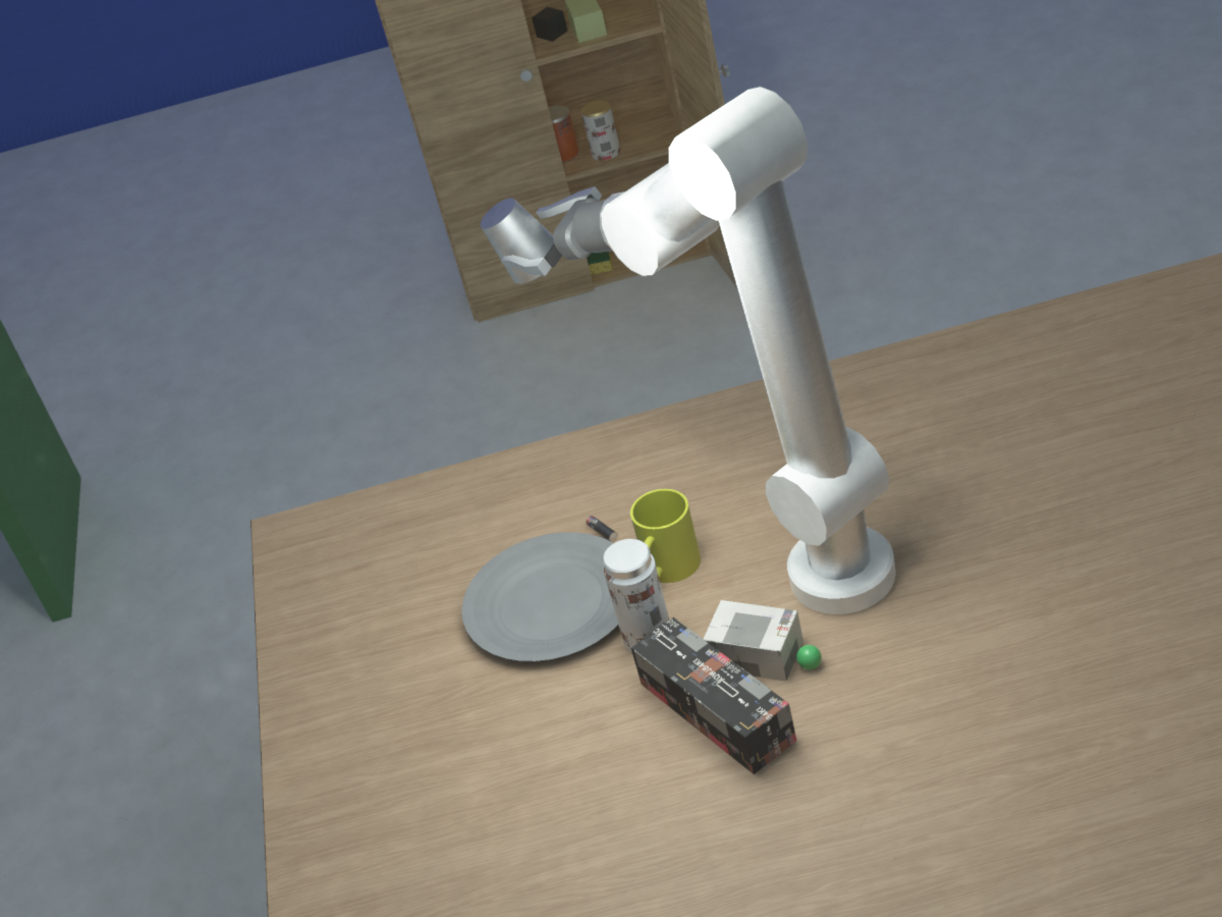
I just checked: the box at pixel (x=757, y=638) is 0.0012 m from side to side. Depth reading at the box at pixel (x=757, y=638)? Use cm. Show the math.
0.0012 m can't be right, so I'll go by the picture.
Physical size ≈ 11.1 cm
Opposite edges: (705, 633), (799, 647)
Apparent size = √((799 - 705)² + (647 - 633)²) = 95 px
Focal length ≈ 1880 px
Depth = focal length · physical size / apparent size = 1880 · 11.1 / 95 = 219.7 cm
